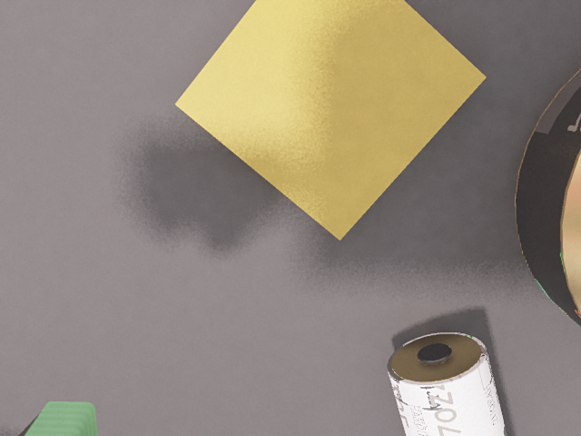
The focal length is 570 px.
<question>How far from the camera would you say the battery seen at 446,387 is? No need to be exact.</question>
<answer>0.14 m</answer>
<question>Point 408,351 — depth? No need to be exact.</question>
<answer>0.16 m</answer>
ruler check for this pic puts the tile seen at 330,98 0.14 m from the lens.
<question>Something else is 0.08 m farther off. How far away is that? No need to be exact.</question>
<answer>0.22 m</answer>
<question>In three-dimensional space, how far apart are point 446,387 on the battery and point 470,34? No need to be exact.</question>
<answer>0.09 m</answer>
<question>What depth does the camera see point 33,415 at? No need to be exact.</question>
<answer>0.17 m</answer>
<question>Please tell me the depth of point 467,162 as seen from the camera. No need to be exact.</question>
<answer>0.15 m</answer>
